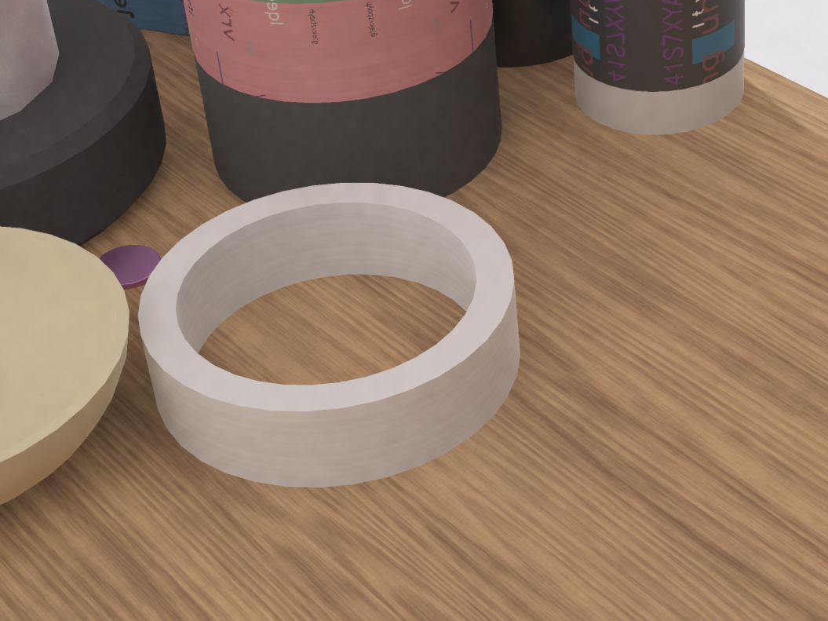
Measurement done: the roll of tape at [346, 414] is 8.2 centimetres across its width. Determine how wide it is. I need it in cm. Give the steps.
Actual span ≈ 8.2 cm (your figure)
Answer: 8.2 cm
